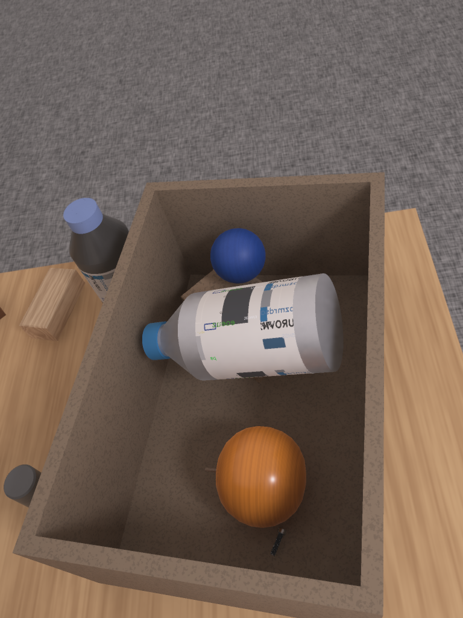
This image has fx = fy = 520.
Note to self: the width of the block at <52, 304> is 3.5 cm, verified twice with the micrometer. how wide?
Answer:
3.5 cm
